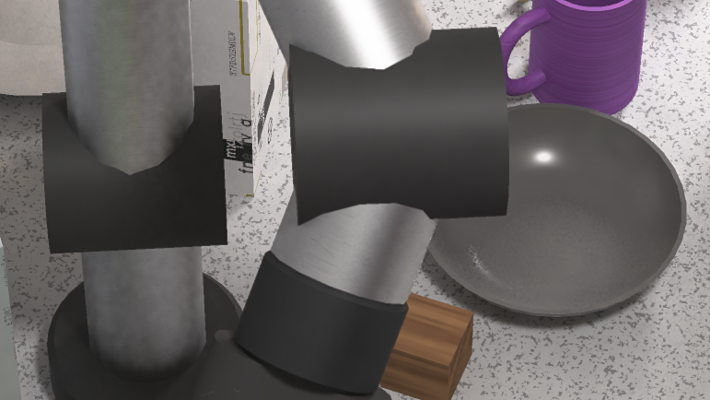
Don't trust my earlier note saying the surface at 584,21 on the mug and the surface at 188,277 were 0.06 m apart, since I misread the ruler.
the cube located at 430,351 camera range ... 1.88 m
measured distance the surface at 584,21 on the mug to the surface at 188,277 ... 0.3 m
